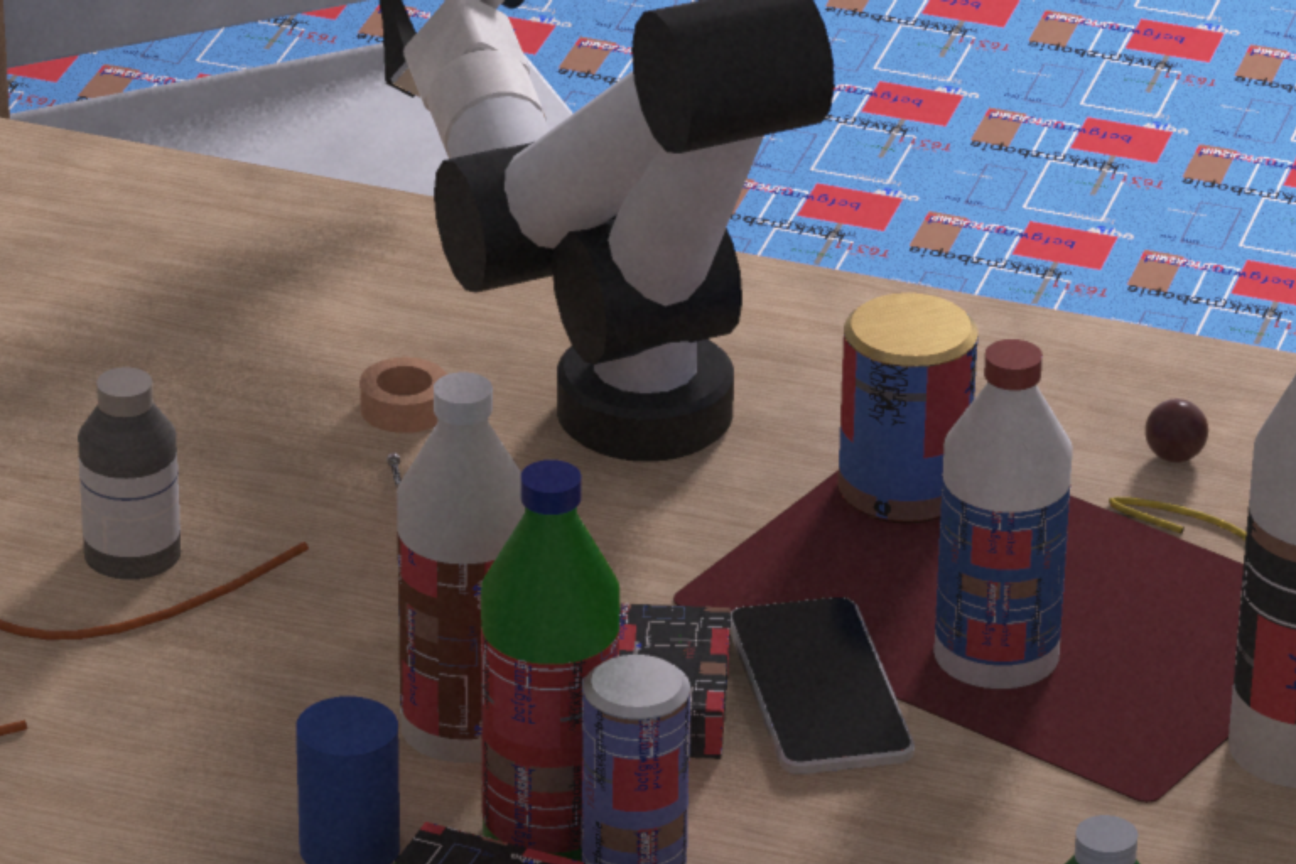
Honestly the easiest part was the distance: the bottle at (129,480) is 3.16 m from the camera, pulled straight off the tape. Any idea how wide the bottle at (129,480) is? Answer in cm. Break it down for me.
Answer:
Distance from the camera = 316.0 cm (as stated)
Edges: (79, 476), (175, 471)
Size in pixels = sqrt((175 - 79)^2 + (476 - 471)^2) = 96 px
Focal length ≈ 5820 px
Real size = distance from the camera * size in pixels / focal length = 316.0 * 96 / 5820 = 5.2 cm
